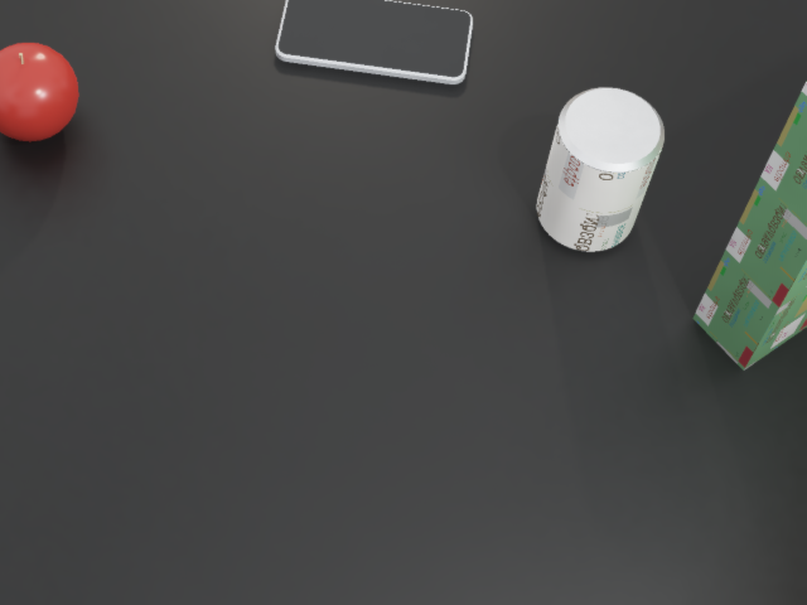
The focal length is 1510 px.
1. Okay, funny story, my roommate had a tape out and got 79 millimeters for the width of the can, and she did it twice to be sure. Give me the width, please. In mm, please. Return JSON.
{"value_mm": 79}
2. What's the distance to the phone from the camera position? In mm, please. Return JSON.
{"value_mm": 1346}
